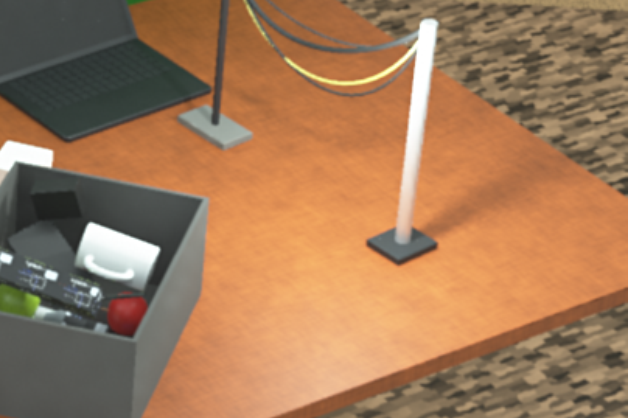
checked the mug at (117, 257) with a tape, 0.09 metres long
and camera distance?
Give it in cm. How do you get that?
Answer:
Actual size = 9.0 cm, as given
Opposite edges: (82, 244), (152, 270)
Apparent size = sqrt((152 - 82)^2 + (270 - 244)^2) = 75 px
Focal length: about 2950 px
Depth = focal length * actual size / apparent size = 2950 * 9.0 / 75 = 354.0 cm
